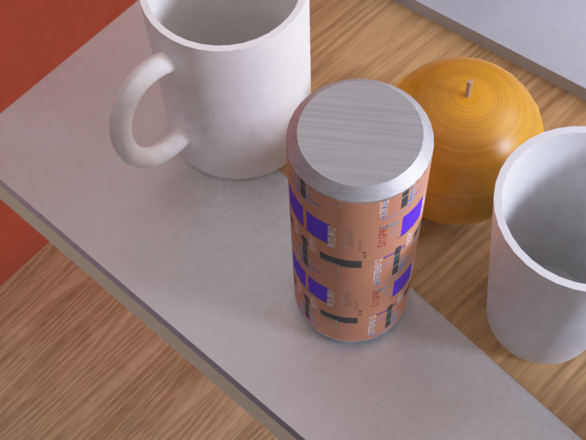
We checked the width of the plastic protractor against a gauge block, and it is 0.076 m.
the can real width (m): 0.052
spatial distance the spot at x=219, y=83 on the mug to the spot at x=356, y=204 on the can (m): 0.116
